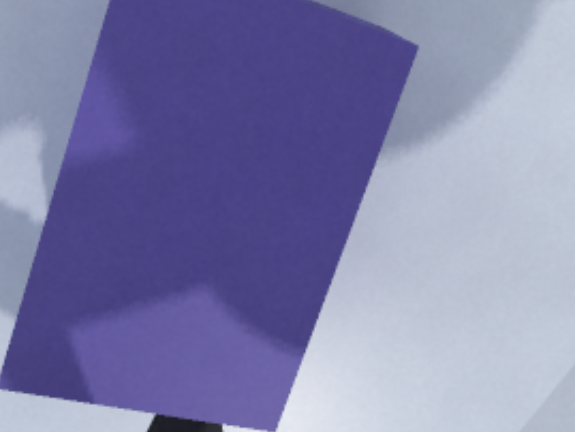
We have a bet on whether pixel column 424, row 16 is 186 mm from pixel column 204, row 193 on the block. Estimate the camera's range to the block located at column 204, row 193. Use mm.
104 mm.
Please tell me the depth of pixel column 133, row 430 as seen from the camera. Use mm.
156 mm.
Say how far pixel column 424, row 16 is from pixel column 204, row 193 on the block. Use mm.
57 mm.
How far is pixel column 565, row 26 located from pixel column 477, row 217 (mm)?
45 mm.
